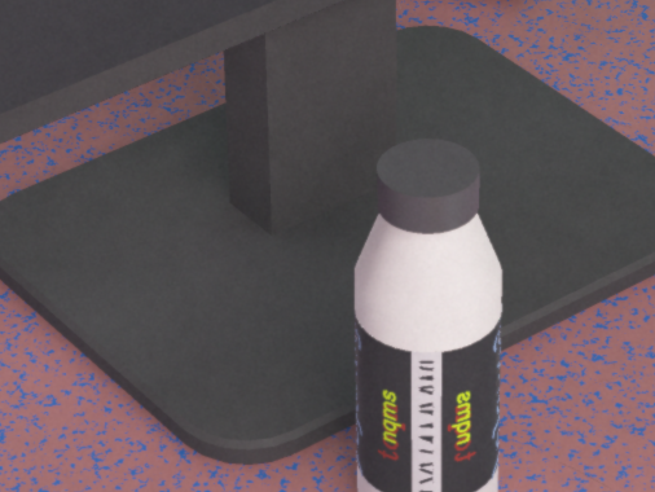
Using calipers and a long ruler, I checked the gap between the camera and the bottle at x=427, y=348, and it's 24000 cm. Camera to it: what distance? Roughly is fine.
It looks closer to 93 cm, so I'd double-check that 24000 cm.

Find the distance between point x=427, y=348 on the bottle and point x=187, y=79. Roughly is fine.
They're about 29 cm apart.

